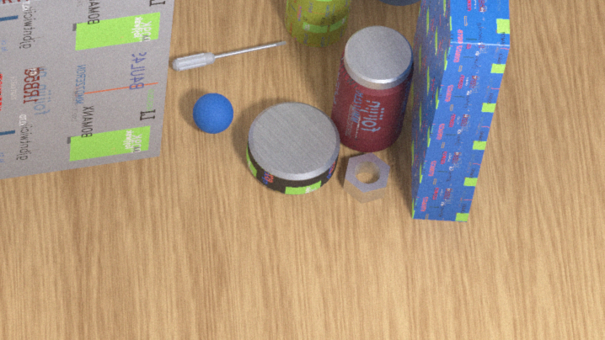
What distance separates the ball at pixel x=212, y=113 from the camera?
approximately 10.5 ft

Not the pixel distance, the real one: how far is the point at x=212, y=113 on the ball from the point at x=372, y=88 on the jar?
approximately 0.5 ft

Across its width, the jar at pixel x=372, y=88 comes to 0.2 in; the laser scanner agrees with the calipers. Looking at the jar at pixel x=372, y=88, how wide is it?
0.2 in can't be right. It looks like about 0.2 ft.

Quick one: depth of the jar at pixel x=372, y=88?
approximately 10.3 ft

